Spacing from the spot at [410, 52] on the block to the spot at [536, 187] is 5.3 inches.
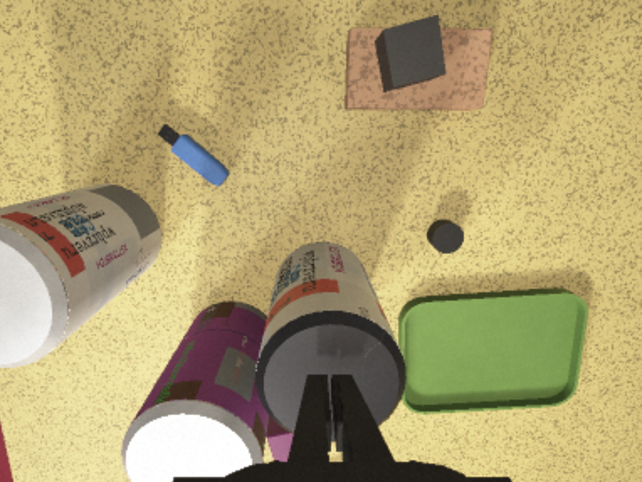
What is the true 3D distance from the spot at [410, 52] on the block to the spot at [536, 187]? 5.3 inches
